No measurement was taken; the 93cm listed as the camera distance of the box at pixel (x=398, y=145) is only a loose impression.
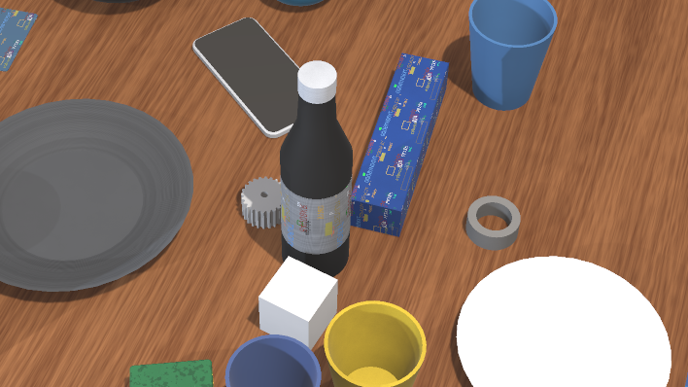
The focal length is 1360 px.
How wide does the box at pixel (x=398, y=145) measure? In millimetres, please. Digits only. 52
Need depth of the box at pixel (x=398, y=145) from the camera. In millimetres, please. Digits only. 1249
